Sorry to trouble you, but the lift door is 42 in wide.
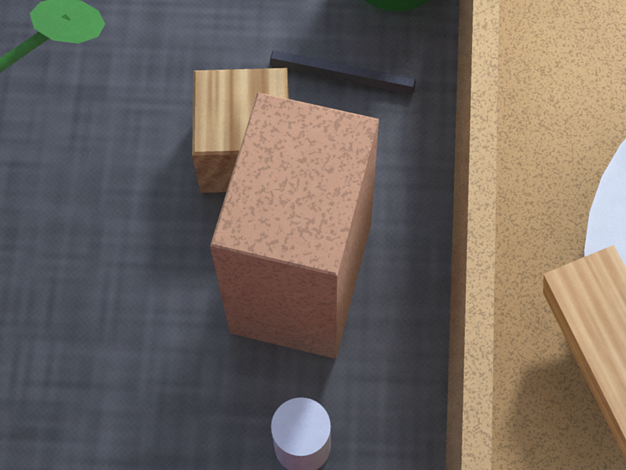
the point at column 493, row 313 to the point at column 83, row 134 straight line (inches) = 8
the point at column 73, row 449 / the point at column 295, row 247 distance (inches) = 6
